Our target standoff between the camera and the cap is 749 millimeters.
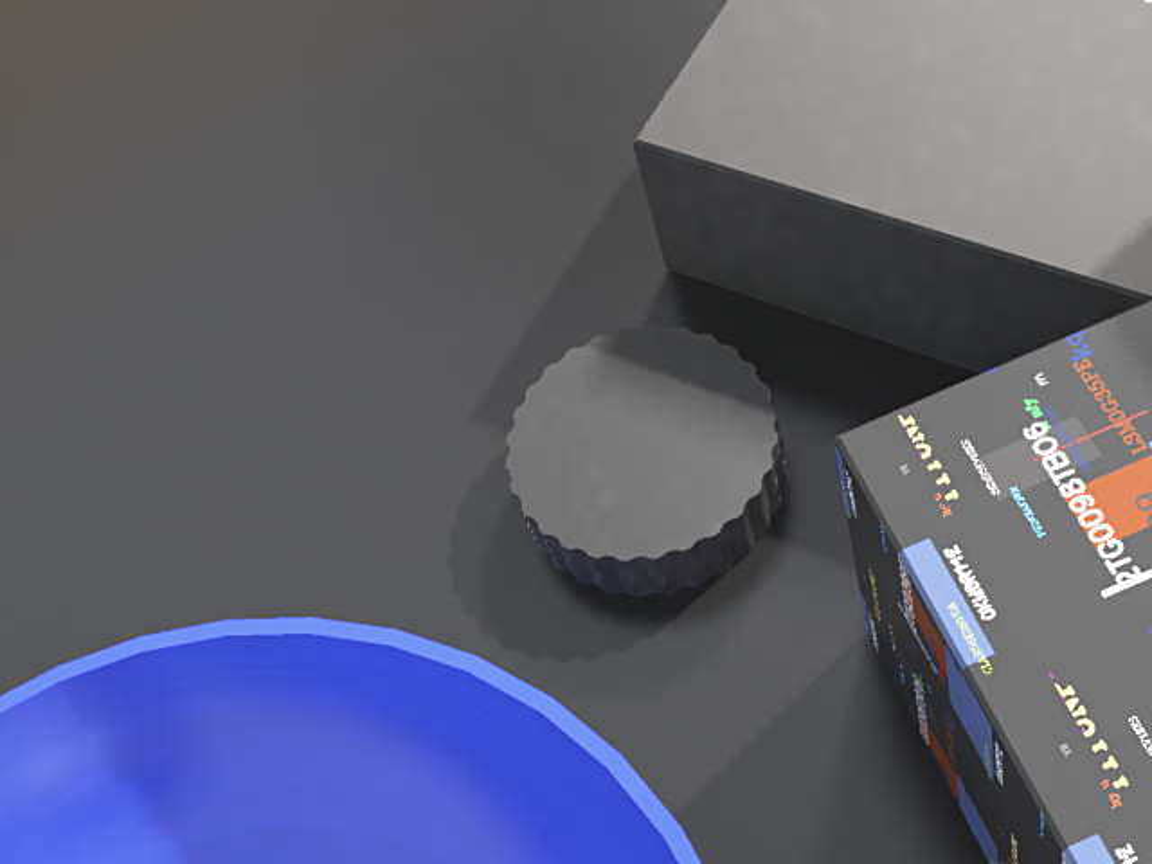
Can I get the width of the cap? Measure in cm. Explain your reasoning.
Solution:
Distance ≈ 36.0 cm
Opposite edges: (516, 498), (779, 423)
Size in the image = √((779 - 516)² + (498 - 423)²) = 273 px
Focal length ≈ 1870 px
True size = distance · size in the image / focal length = 36.0 · 273 / 1870 = 5.3 cm
